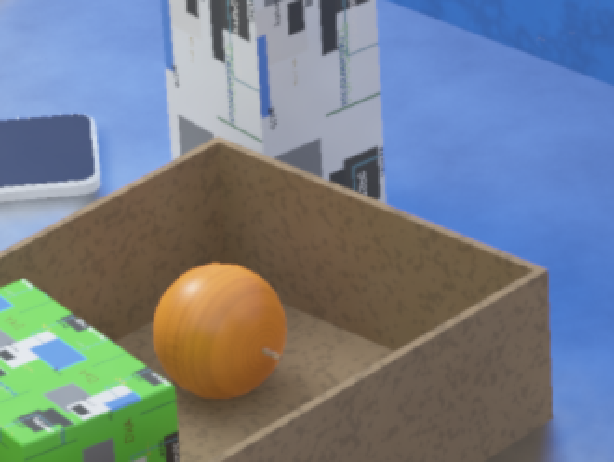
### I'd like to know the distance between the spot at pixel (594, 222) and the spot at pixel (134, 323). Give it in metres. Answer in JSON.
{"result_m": 0.23}

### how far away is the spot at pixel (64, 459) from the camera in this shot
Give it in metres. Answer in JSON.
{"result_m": 2}

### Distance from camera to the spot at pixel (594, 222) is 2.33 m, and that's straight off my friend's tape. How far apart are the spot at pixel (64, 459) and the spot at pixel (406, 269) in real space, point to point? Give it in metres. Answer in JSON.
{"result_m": 0.26}

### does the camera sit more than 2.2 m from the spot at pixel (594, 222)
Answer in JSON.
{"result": true}

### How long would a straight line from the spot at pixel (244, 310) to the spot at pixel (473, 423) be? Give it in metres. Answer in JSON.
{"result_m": 0.11}

